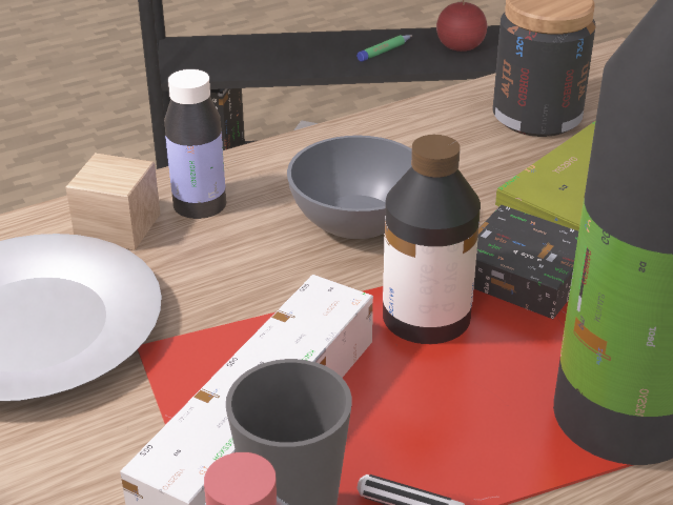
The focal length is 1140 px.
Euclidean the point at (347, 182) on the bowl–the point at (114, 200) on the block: 189 millimeters
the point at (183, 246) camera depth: 862 millimeters
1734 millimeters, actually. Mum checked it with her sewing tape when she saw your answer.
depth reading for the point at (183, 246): 1734 millimeters
